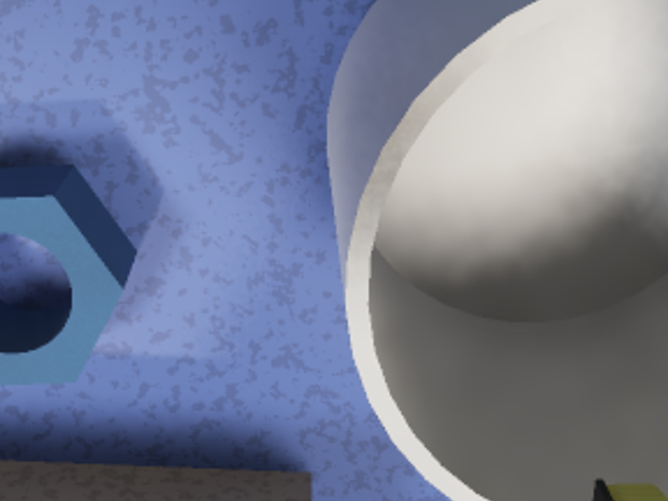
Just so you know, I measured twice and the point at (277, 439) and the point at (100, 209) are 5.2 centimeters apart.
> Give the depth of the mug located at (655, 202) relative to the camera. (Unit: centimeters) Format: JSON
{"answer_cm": 17.3}
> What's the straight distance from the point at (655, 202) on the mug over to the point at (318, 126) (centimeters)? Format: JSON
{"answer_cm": 5.5}
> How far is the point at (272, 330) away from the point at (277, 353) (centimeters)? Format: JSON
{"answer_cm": 0.4}
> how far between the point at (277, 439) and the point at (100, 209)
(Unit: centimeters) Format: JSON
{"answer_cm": 5.2}
